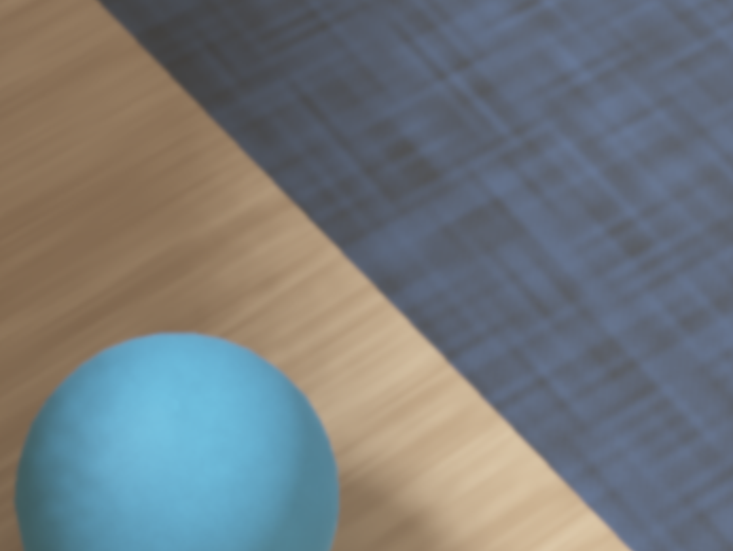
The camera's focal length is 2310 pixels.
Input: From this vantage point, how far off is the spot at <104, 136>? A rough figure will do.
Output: Around 19 in.
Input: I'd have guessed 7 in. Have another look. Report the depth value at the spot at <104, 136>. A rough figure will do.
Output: Its depth is about 19 in.
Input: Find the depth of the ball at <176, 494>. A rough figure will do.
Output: Somewhere near 15 in.
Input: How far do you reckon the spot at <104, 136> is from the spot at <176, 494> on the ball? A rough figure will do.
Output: 5 in or so.
